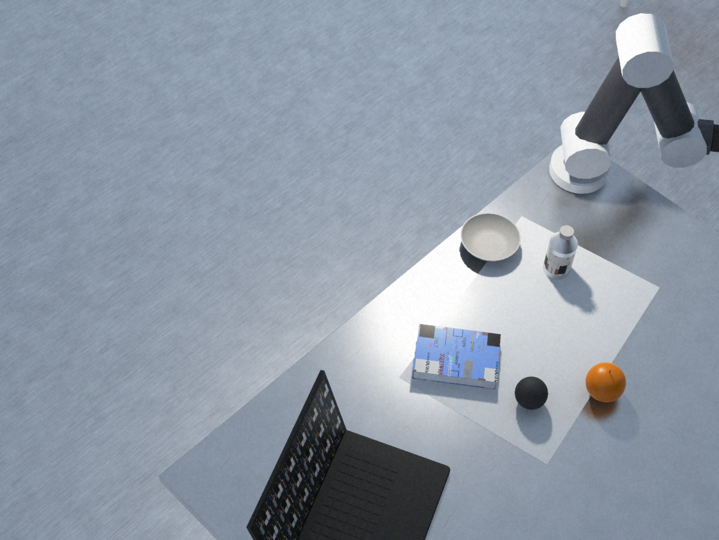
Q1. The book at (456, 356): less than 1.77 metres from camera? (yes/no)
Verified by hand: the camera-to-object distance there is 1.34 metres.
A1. Yes.

